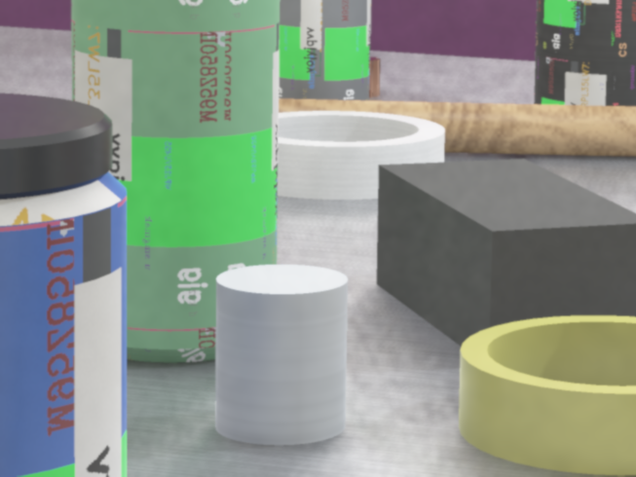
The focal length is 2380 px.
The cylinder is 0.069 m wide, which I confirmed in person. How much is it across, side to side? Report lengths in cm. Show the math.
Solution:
True size = 6.9 cm (your figure)
No estimate is needed, so the answer is 6.9 cm.
